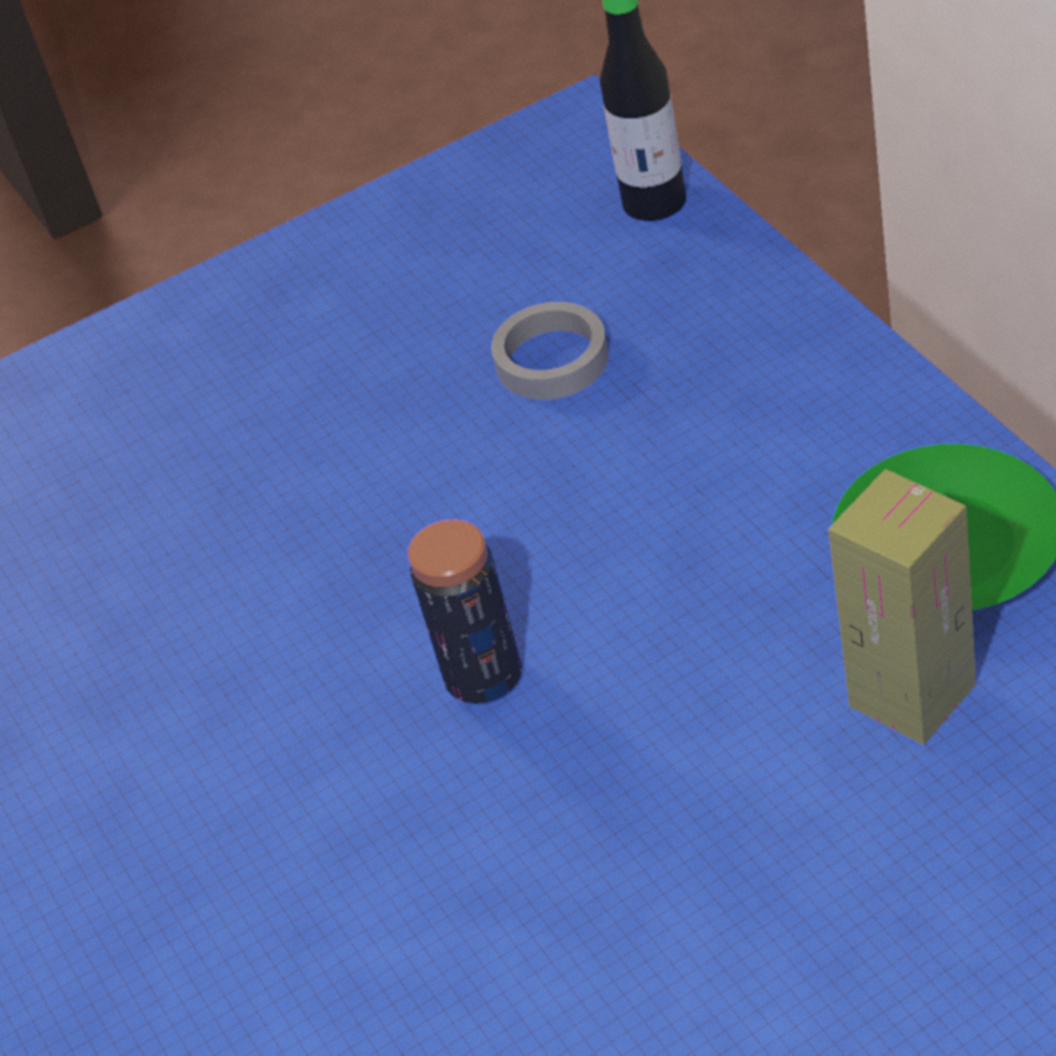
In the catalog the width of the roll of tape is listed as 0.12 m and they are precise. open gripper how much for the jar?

0.07 m.

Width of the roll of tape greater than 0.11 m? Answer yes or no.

Yes.

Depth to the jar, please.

2.15 m.

